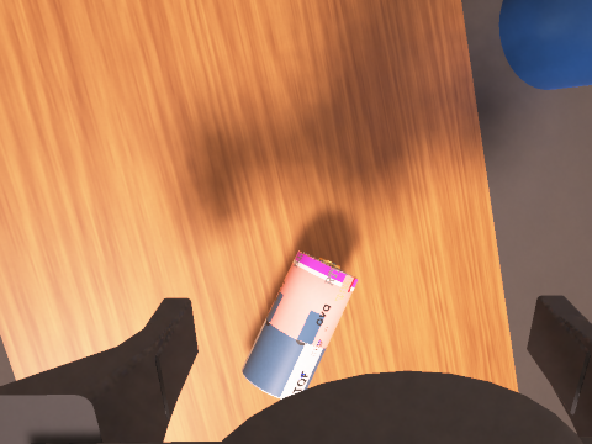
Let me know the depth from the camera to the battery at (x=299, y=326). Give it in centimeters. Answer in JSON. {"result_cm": 14.9}
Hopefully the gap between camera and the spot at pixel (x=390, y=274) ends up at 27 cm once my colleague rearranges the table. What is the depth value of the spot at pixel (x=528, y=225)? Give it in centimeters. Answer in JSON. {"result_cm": 20.5}
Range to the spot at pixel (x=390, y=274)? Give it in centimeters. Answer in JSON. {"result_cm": 18.4}
